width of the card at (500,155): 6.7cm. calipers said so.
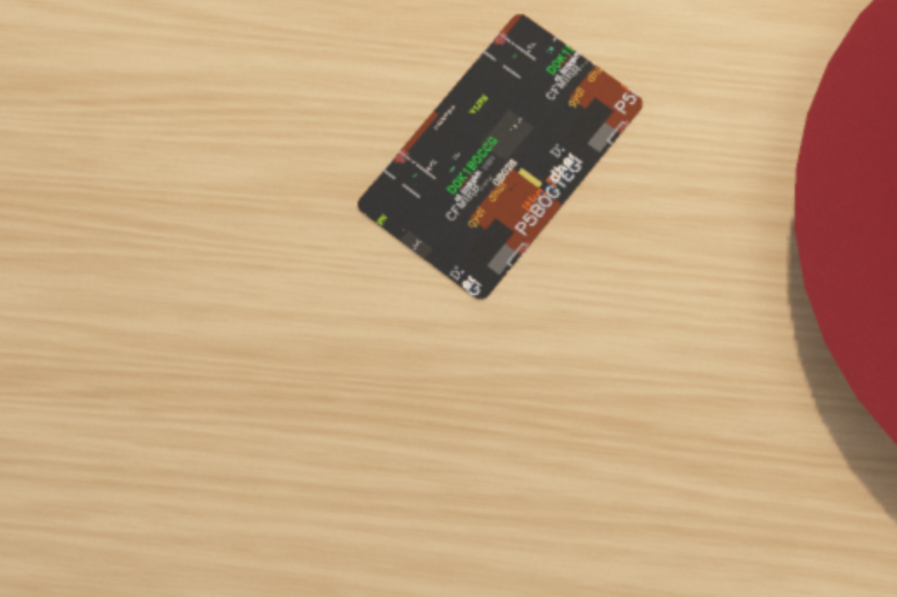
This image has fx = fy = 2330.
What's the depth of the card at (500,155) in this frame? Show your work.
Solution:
True span ≈ 6.7 cm (as stated)
Endpoints: (439, 103), (561, 203)
Apparent span = √((561 - 439)² + (203 - 103)²) = 158 px
Depth = focal length · true span / apparent span = 2330 · 6.7 / 158 = 98.8 cm
